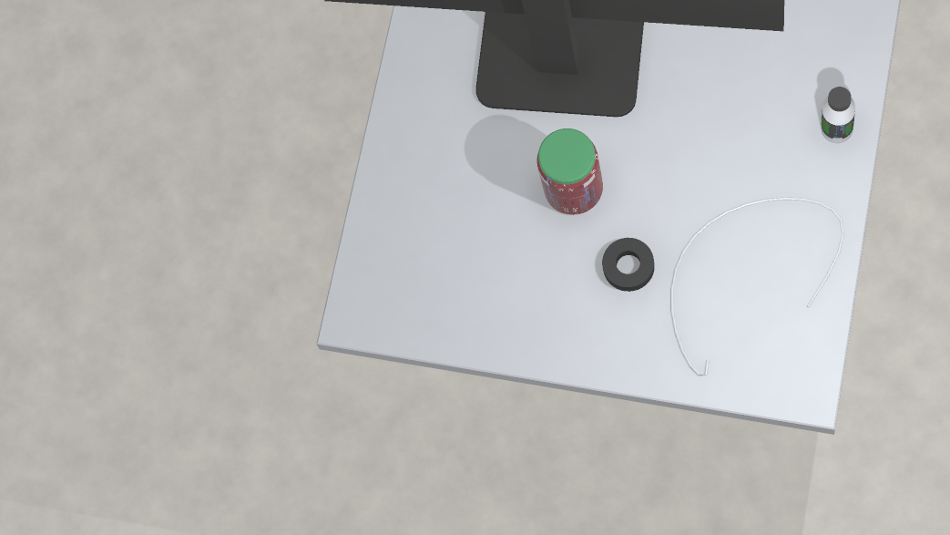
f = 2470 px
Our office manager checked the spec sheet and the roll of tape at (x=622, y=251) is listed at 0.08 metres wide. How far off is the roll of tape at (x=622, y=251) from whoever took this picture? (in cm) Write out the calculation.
True size ≈ 8.0 cm (as stated)
Edge pixels: (602, 264), (654, 264)
Size in the image = 654 - 602 = 52 px
Distance = focal length · true size / size in the image = 2470 · 8.0 / 52 = 380.0 cm
